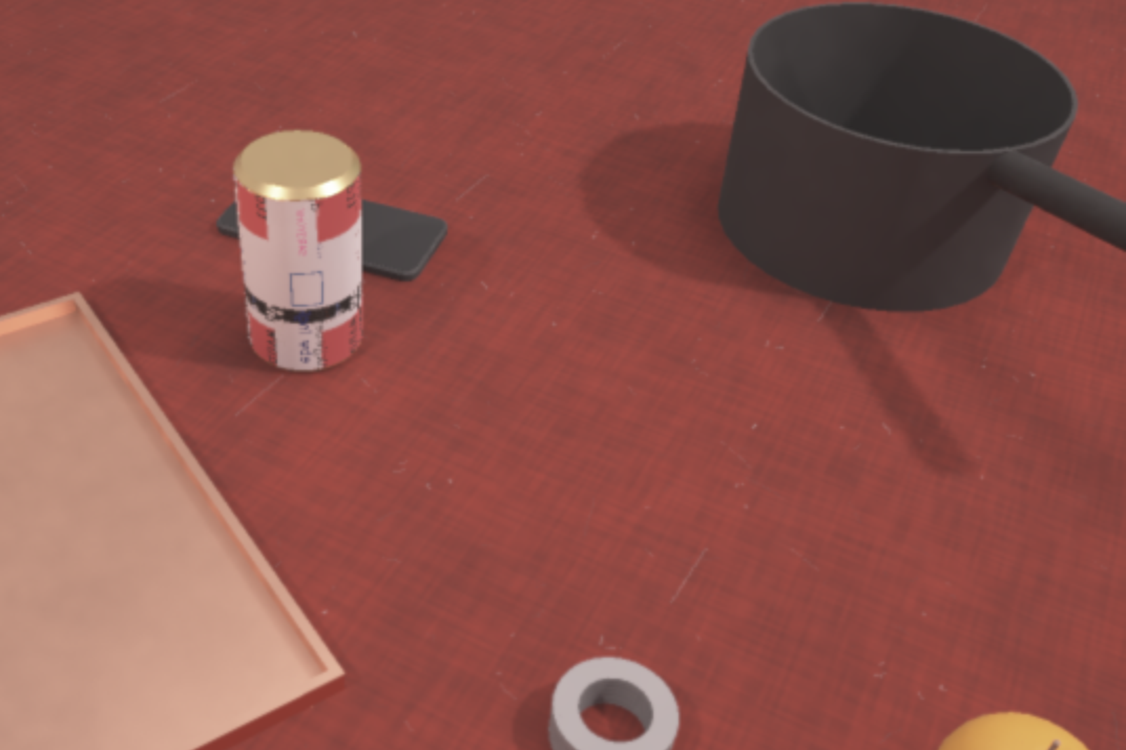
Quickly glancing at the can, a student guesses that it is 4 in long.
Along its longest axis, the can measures 5 in.
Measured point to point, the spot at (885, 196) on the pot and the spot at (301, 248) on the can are 13 in apart.
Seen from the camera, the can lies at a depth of 25 in.
